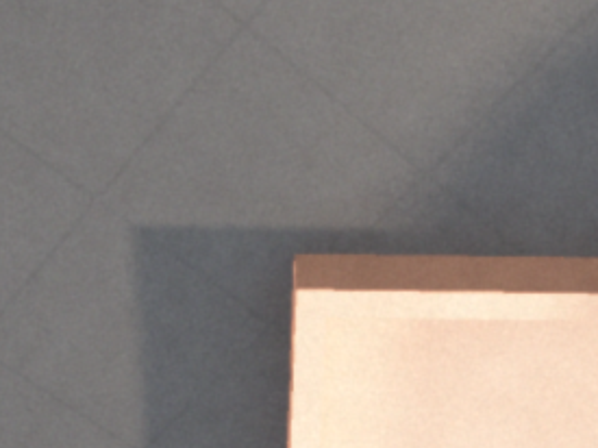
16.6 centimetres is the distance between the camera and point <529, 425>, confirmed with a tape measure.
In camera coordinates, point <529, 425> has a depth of 16.6 centimetres.
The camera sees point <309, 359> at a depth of 14.9 centimetres.
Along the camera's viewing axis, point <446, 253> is 15.4 centimetres out.
